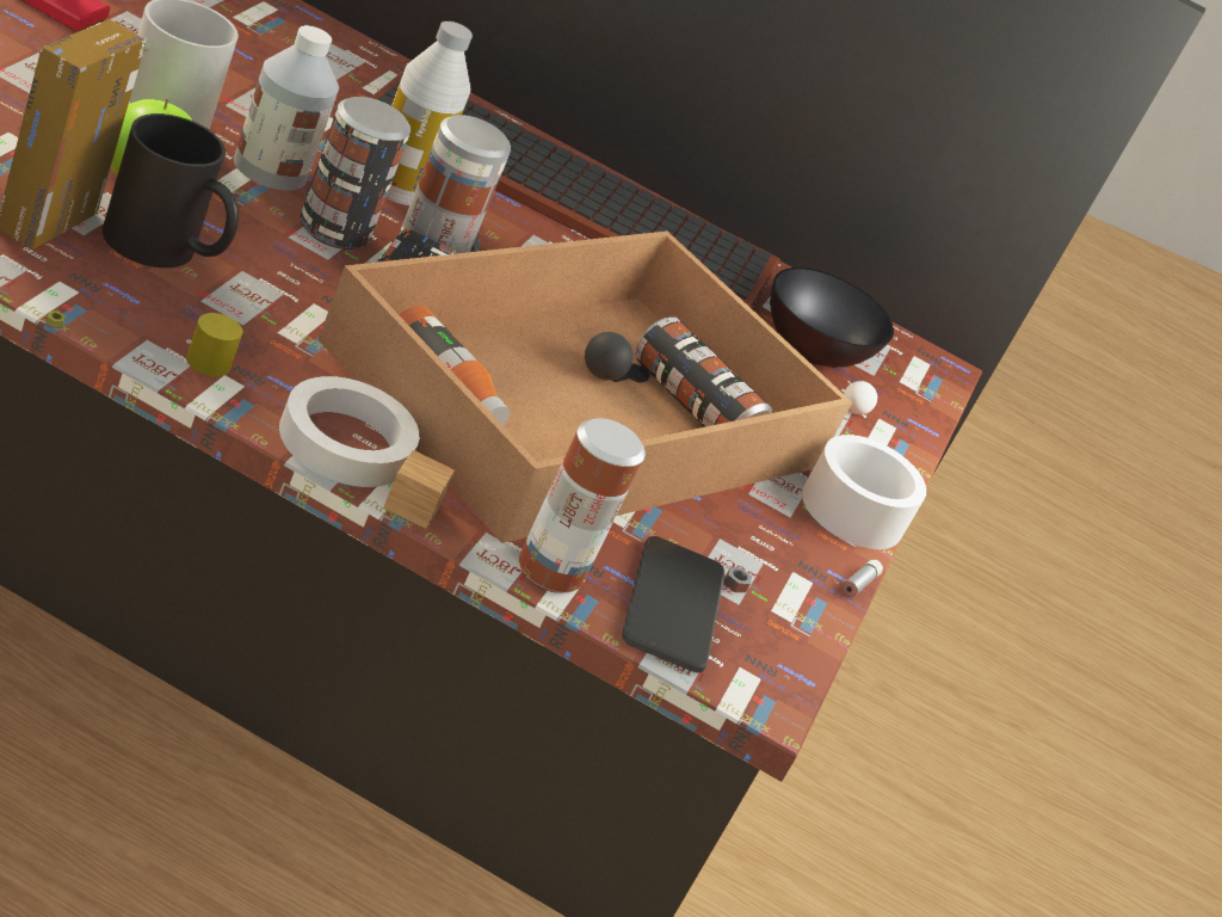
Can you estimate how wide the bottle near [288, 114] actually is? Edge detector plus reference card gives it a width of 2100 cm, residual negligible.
About 7 cm, going by the photo. Is 2100 cm a typo?
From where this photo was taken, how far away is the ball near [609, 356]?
183 cm
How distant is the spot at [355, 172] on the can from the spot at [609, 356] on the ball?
27 cm
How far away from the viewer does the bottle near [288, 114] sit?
187 cm
